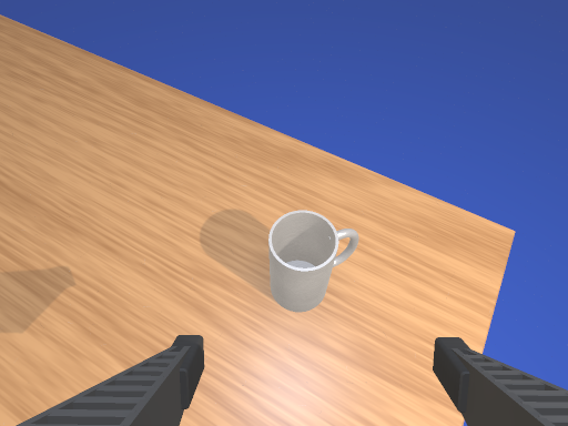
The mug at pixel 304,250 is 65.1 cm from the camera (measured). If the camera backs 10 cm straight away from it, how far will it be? 75.1 cm.
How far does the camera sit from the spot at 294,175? 80.1 cm.
